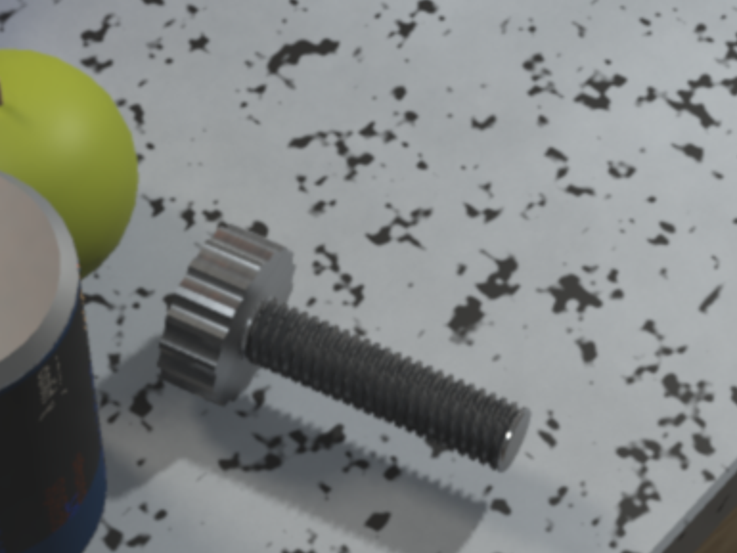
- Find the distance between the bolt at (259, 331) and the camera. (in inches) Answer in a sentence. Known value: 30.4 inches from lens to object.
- The range from the camera to the bolt at (259, 331) is 30.4 inches.
